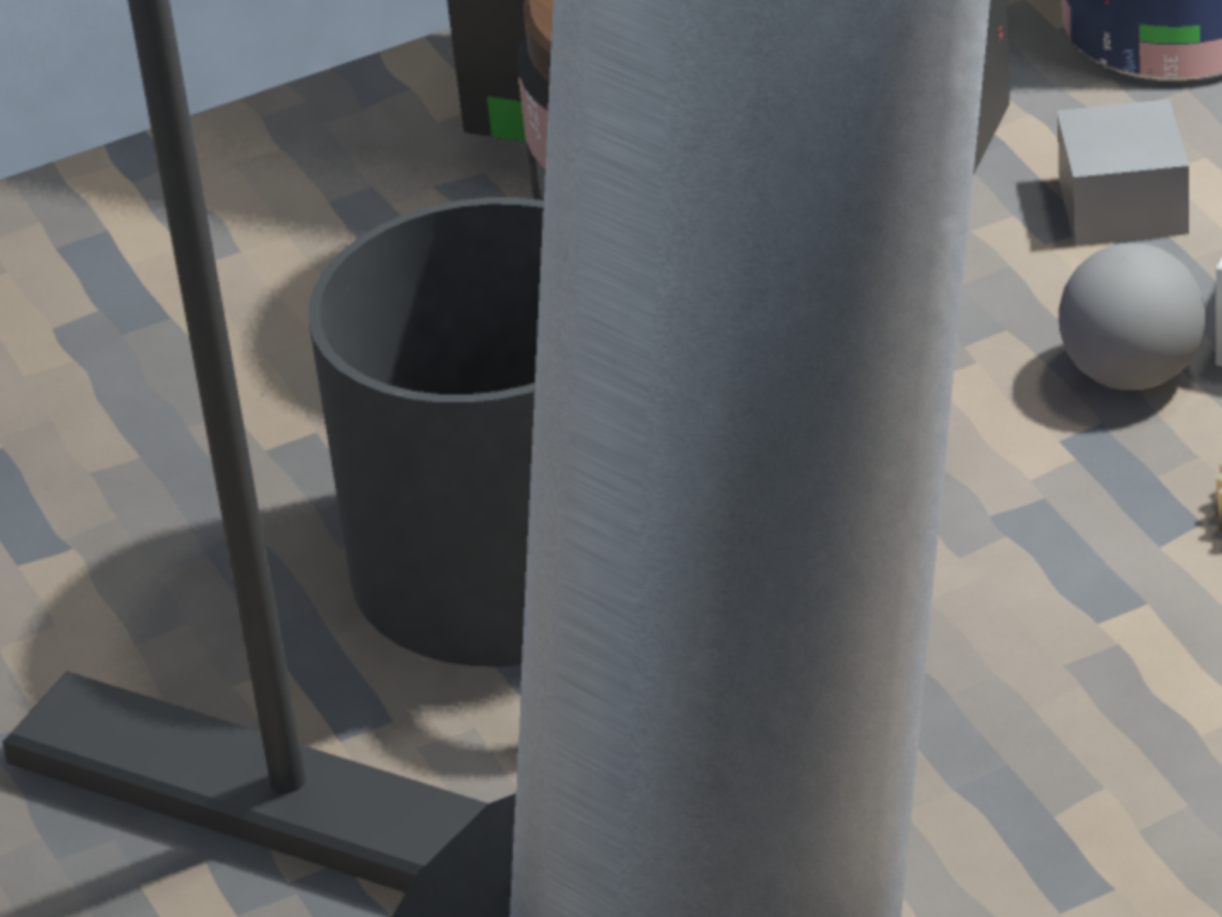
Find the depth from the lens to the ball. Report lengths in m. 1.2 metres
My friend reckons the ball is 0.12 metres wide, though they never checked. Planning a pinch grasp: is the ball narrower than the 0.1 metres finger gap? Yep
